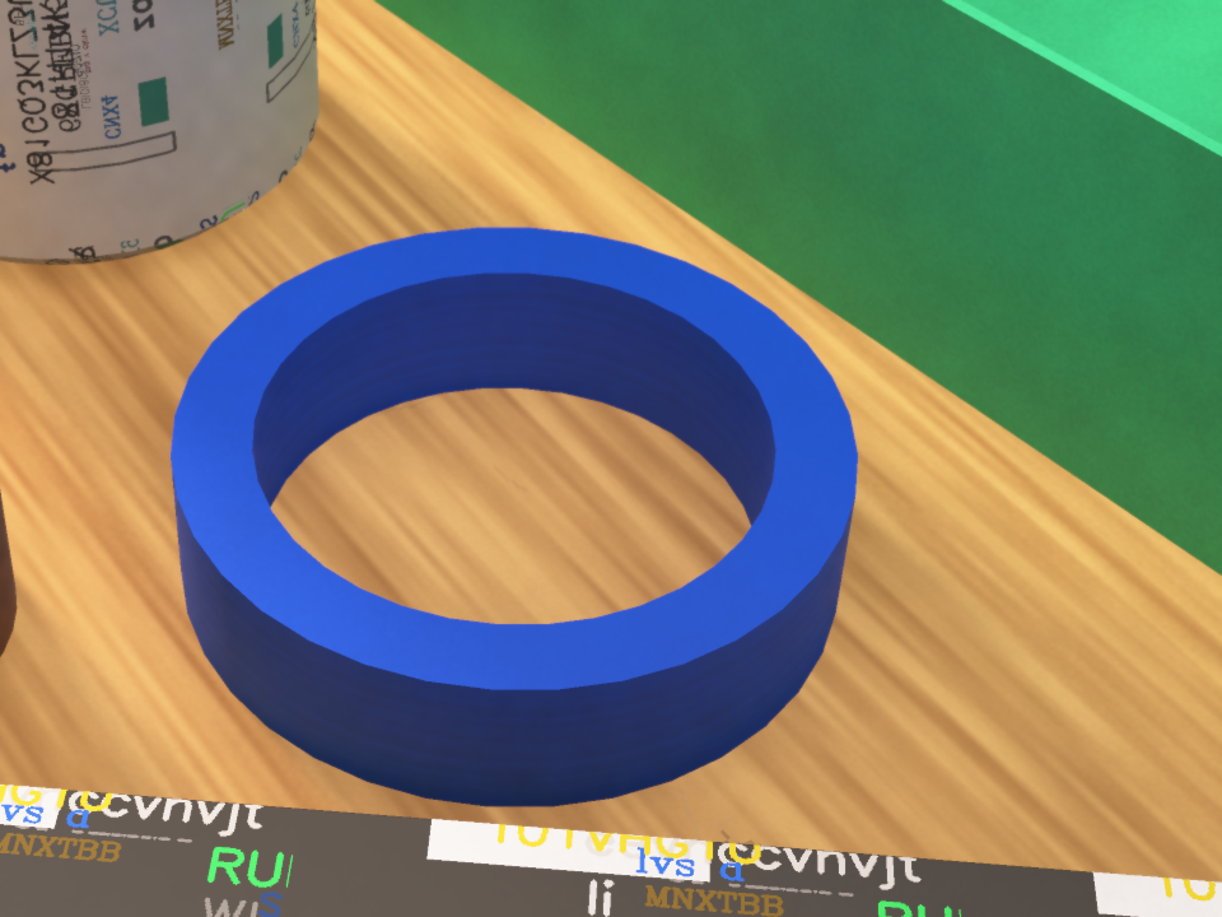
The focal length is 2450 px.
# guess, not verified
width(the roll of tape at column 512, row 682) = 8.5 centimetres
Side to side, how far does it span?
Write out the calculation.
Depth ≈ 34.4 cm
Endpoints: (176, 517), (850, 517)
Span in pixels = 850 - 176 = 674 px
Physical span = depth · span in pixels / focal length = 34.4 · 674 / 2450 = 9.5 cm
